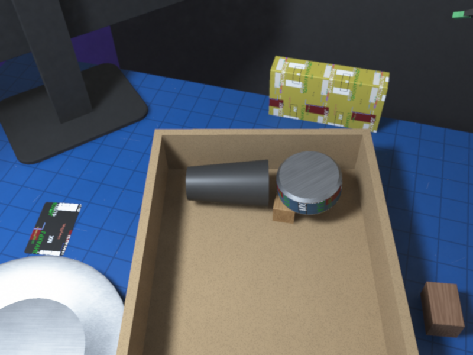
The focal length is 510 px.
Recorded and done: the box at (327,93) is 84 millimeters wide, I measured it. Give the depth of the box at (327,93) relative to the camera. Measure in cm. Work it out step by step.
True size = 8.4 cm (your figure)
Endpoints: (322, 123), (331, 63)
Apparent size = sqrt((331 - 322)**2 + (123 - 63)**2) = 61 px
Distance from the camera = focal length * true size / apparent size = 510 * 8.4 / 61 = 70.2 cm
